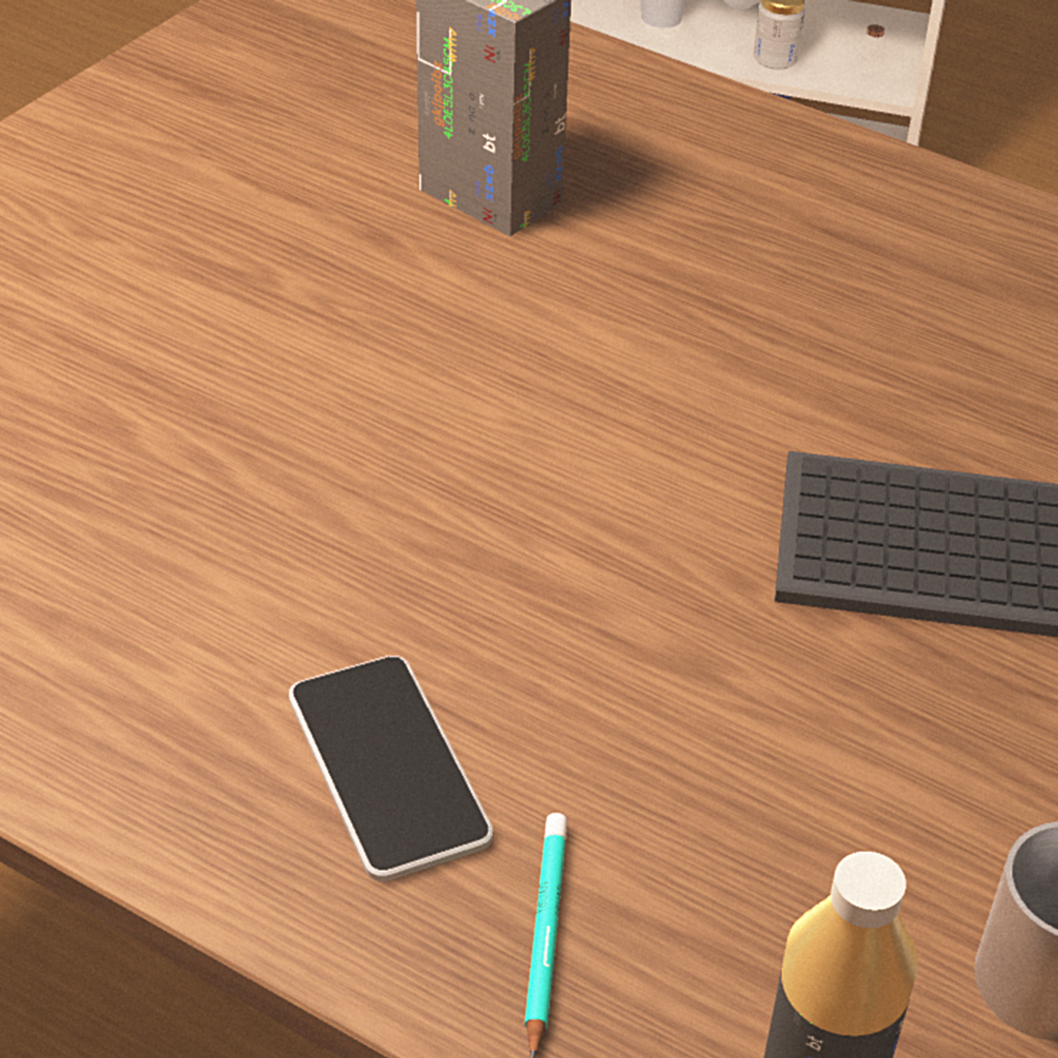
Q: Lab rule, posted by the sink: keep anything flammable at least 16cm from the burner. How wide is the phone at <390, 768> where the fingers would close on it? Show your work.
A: Depth ≈ 107.8 cm
Endpoints: (331, 792), (447, 740)
Span in pixels = √((447 - 331)² + (792 - 740)²) = 127 px
Focal length ≈ 1980 px
Real span = depth × span in pixels / focal length = 107.8 × 127 / 1980 = 6.9 cm
